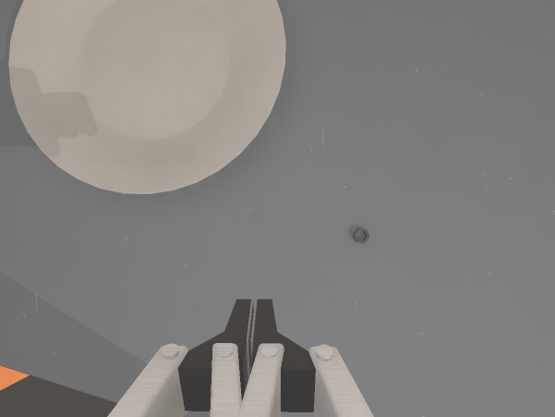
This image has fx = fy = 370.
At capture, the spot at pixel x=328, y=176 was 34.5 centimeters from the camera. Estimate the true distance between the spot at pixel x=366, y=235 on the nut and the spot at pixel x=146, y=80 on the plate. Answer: ~25.3 centimeters
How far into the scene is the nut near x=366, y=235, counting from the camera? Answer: ~33.4 centimeters
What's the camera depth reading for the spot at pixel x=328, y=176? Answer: 34.5 centimeters
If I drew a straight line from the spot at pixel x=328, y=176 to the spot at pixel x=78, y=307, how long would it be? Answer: ~26.5 centimeters
